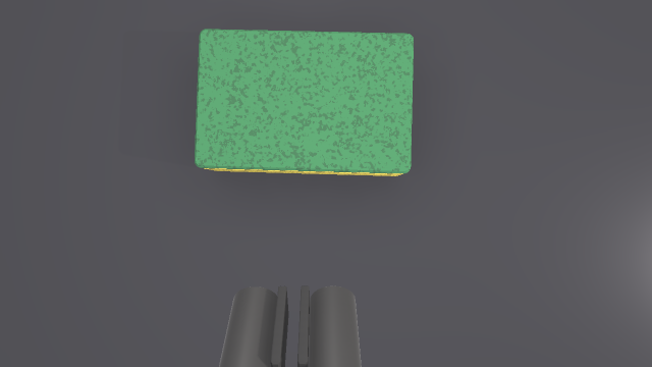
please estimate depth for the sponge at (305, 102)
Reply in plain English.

The sponge at (305, 102) sits about 7.8 inches away.

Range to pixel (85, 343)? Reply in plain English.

Depth: 8.9 inches.

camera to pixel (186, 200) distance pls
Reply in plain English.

It's roughly 9 inches from the lens.

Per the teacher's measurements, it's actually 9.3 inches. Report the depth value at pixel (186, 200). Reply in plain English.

Using the given value, 9.3 inches.

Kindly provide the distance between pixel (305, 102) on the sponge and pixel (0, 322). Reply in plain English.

8.4 inches

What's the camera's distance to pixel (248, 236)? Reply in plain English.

The depth is 9.2 inches.

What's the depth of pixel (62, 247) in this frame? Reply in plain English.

The camera is 9.3 inches from pixel (62, 247).

